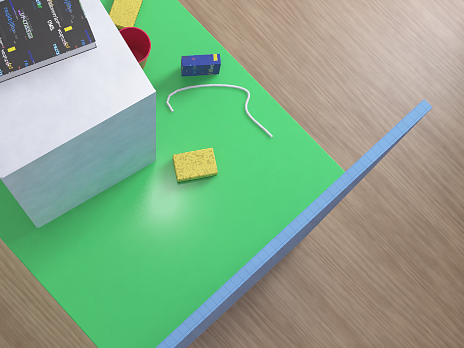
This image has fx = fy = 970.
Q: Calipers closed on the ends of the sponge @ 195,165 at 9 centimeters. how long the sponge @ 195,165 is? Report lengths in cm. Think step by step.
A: Real size = 9.0 cm (your figure)
So the length is 9.0 cm.
